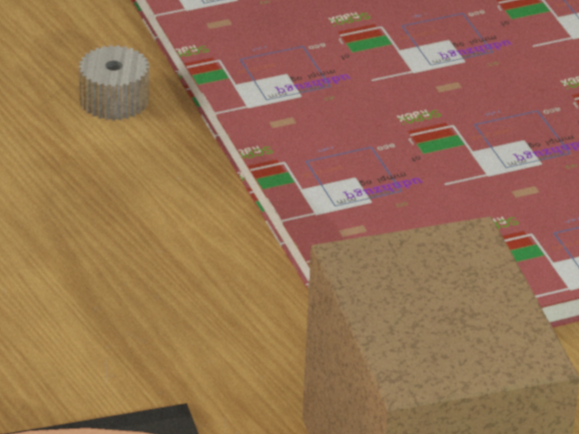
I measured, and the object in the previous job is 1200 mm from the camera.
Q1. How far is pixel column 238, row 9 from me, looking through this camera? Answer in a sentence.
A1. The depth is 1024 mm.

